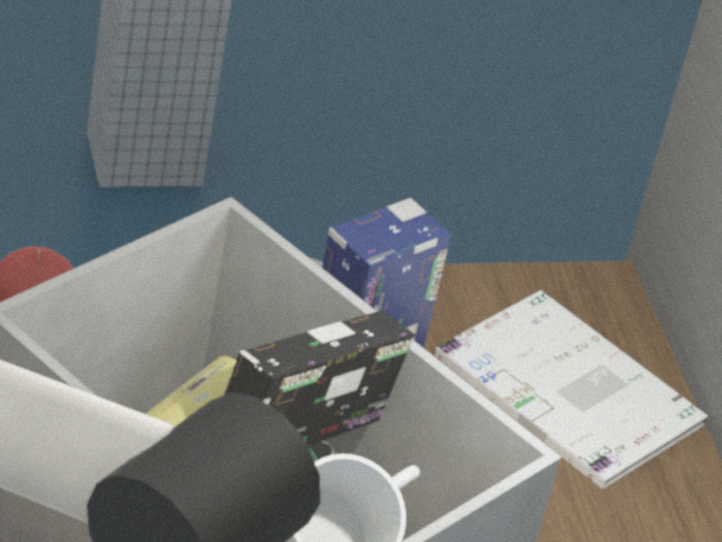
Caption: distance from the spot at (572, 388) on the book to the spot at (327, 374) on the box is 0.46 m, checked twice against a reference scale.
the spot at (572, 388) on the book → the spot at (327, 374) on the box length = 0.46 m
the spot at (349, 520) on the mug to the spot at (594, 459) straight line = 0.39 m
